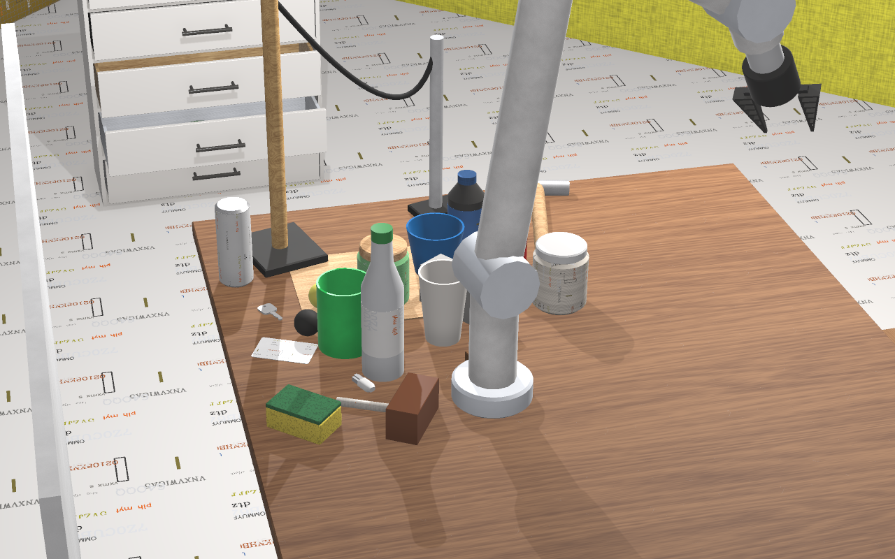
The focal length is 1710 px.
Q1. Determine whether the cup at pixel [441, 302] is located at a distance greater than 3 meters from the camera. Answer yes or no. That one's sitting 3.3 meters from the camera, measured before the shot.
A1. yes

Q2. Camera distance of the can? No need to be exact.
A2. about 3.5 meters

